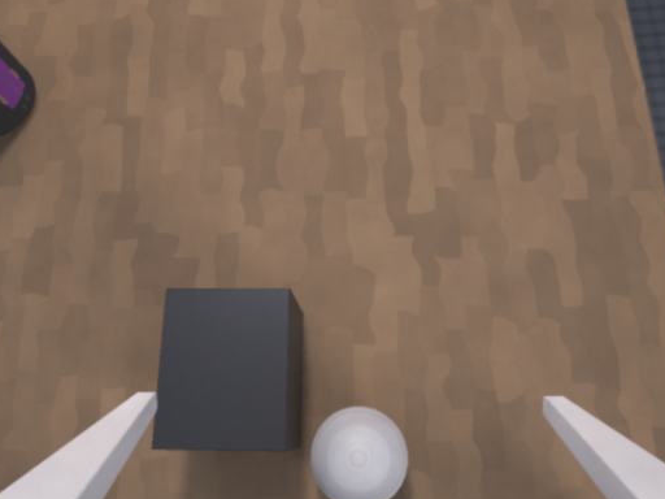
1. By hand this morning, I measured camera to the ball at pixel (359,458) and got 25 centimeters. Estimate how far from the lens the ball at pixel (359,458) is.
25 centimeters
